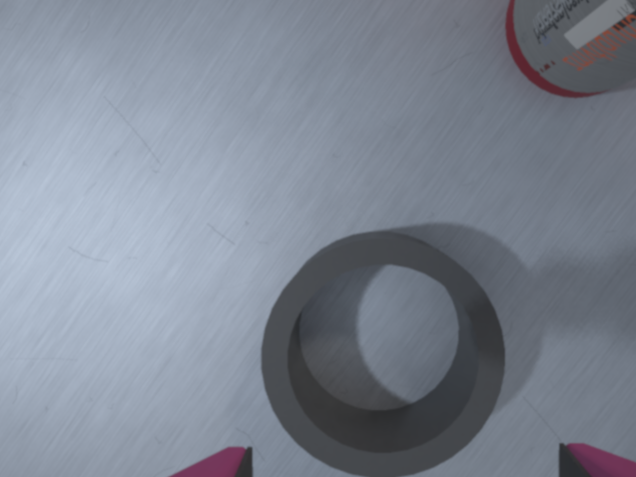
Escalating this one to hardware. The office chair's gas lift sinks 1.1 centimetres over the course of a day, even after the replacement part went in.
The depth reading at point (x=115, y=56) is 28.2 centimetres.
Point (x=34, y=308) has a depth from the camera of 29.3 centimetres.
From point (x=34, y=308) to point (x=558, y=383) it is 25.3 centimetres.
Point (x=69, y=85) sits 28.4 centimetres from the camera.
